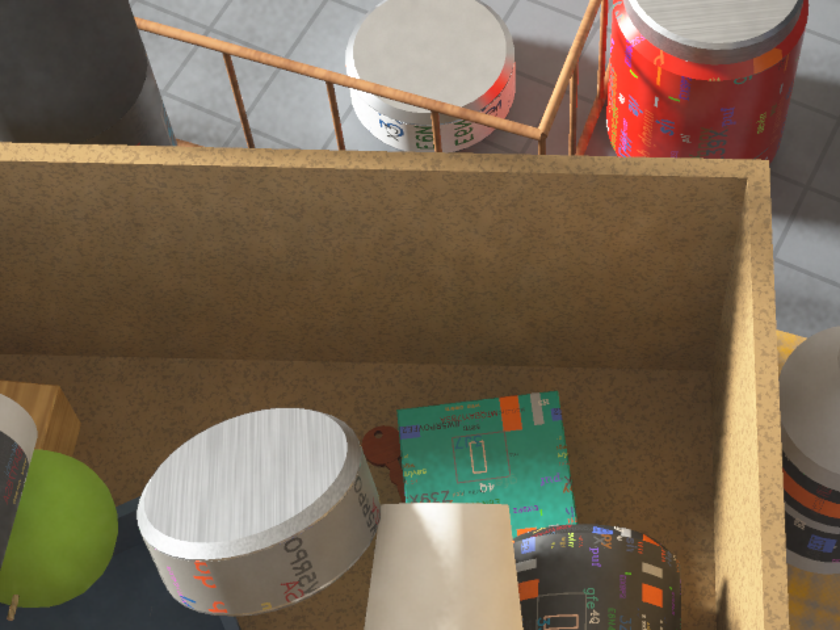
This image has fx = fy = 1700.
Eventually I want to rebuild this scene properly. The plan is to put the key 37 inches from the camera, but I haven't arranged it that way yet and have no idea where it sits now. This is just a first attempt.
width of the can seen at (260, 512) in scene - 3 inches
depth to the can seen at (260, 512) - 24 inches
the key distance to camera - 31 inches
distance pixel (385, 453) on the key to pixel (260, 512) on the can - 7 inches
